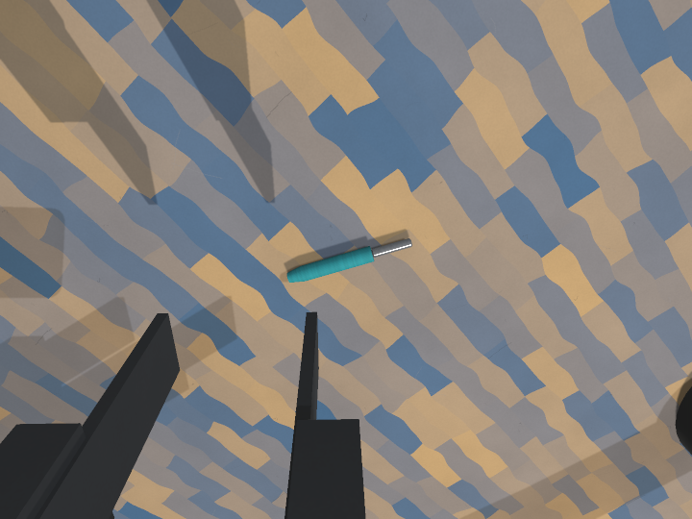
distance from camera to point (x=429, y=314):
211 millimetres.
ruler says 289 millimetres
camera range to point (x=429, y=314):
289 millimetres.
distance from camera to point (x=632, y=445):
348 millimetres.
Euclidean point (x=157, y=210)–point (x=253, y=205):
56 millimetres.
